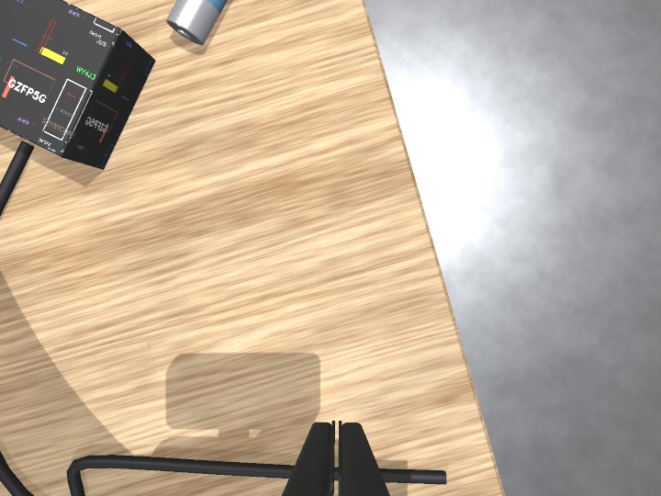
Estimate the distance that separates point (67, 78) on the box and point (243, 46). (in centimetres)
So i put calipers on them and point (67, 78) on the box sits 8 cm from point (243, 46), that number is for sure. 8 cm.
